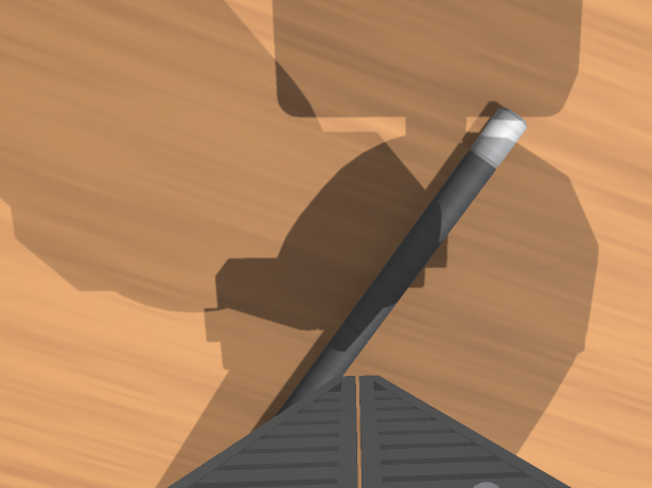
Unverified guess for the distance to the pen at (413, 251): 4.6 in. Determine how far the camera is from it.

Roughly 5.5 in.

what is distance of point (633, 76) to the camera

Roughly 5.2 in.

